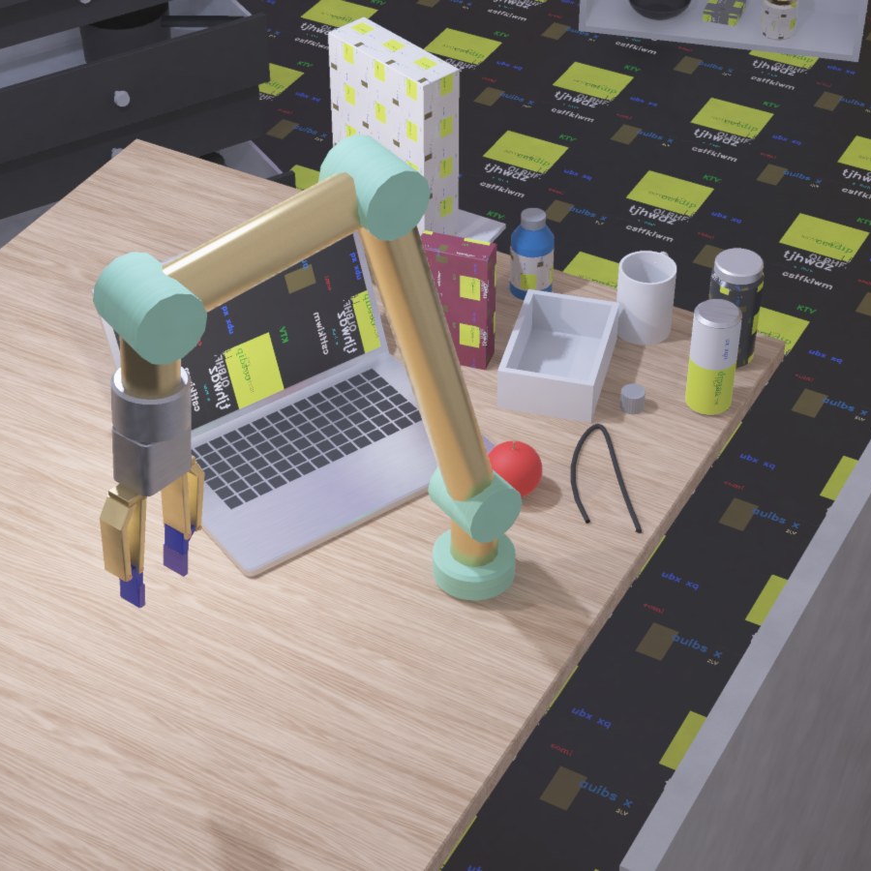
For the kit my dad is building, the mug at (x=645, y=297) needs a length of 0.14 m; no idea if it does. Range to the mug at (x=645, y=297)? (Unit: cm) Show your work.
Physical span: about 11.3 cm
Edge pixels: (642, 345), (649, 251)
Span in the image = sqrt((649 - 642)^2 + (345 - 251)^2) = 94 px
Focal length: about 1920 px
Distance = focal length * physical span / span in the image = 1920 * 11.3 / 94 = 230.8 cm
